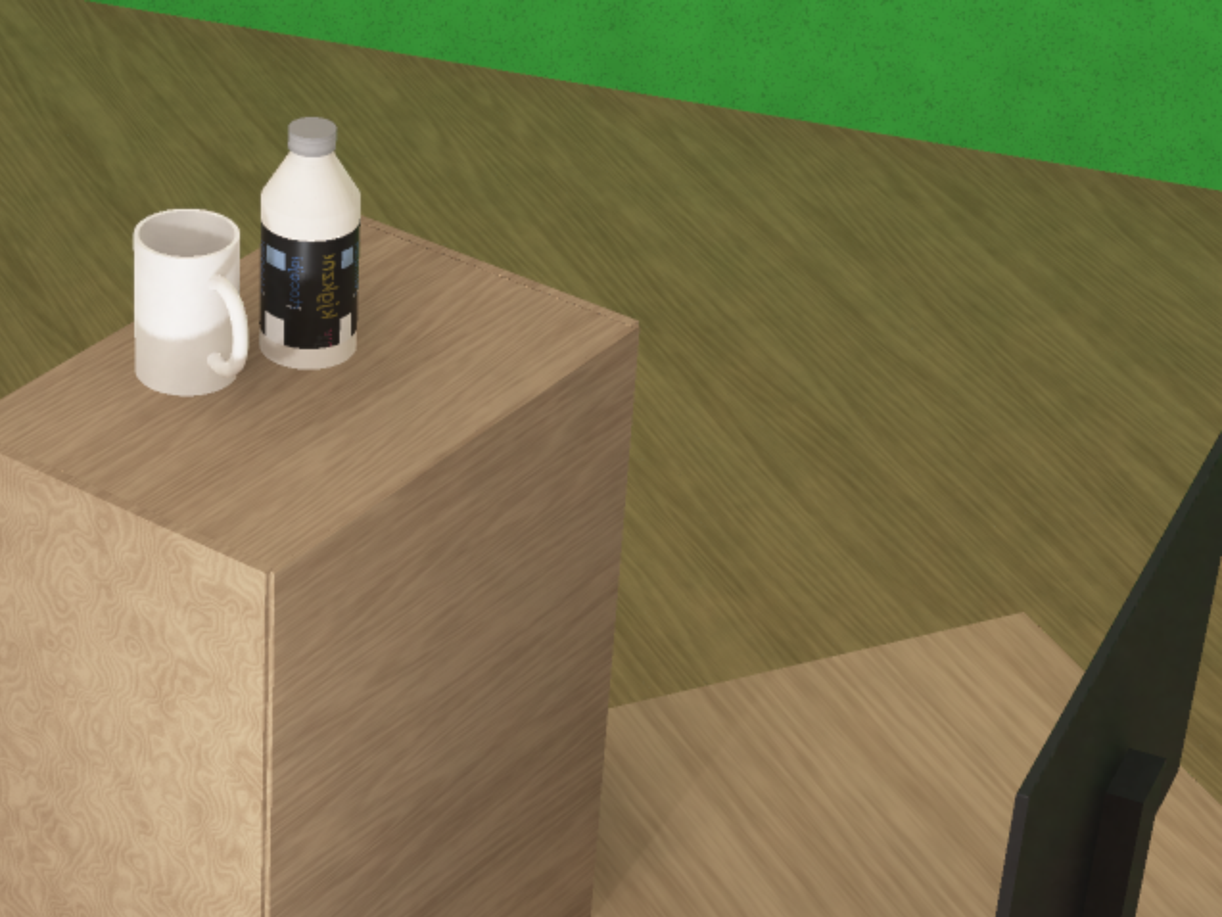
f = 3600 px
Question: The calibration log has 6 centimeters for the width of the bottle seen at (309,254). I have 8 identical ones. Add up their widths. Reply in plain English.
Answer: That comes to 48 centimeters.

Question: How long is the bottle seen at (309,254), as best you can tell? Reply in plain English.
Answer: 16 centimeters.

